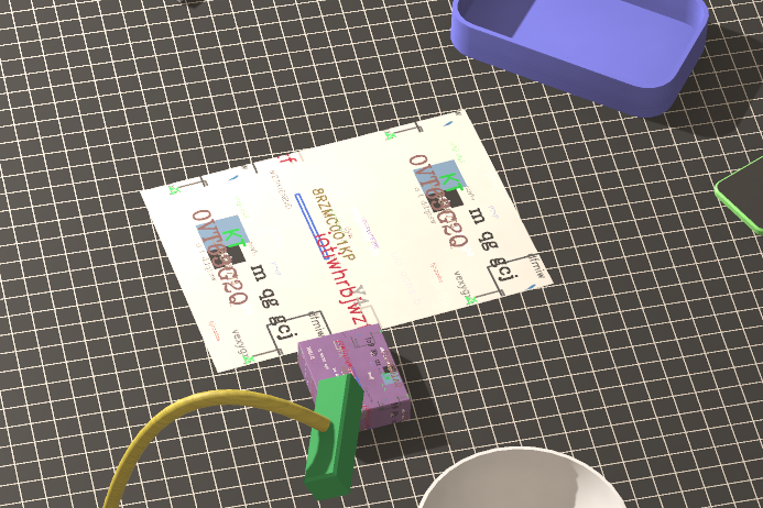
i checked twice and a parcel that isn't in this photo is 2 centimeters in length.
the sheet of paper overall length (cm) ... 29
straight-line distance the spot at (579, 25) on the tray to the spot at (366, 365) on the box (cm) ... 45
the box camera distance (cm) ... 319
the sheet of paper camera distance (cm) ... 331
